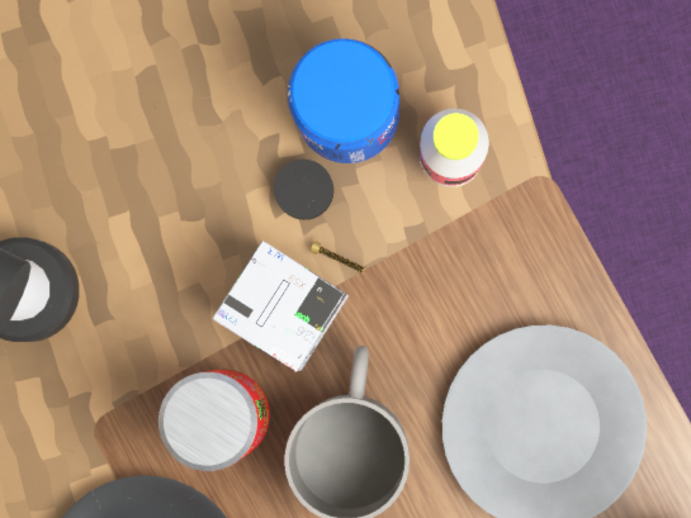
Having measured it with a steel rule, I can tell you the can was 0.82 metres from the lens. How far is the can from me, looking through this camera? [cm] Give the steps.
Depth ≈ 82.0 cm (your figure)
So the depth is 82.0 cm.
